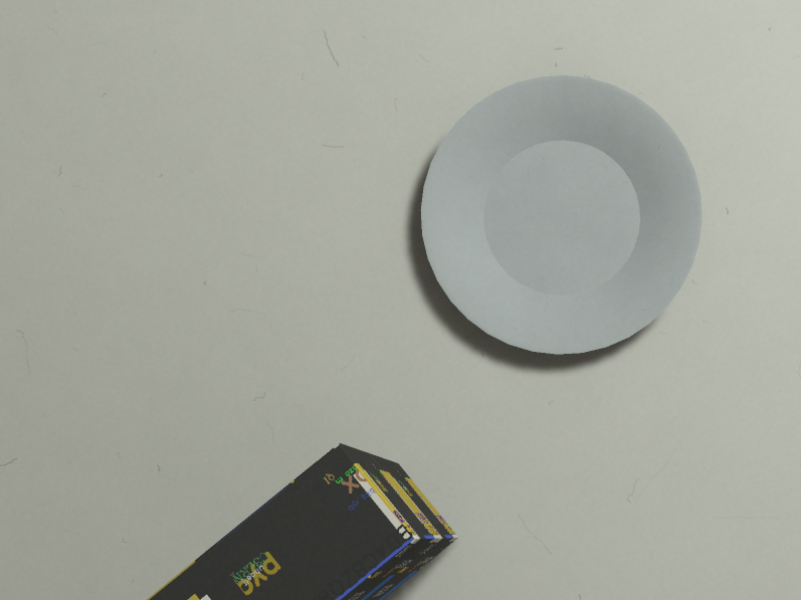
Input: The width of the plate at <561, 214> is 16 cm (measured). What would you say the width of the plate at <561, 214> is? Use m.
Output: 0.16 meters
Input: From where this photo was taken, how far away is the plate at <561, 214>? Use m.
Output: 1.28 meters
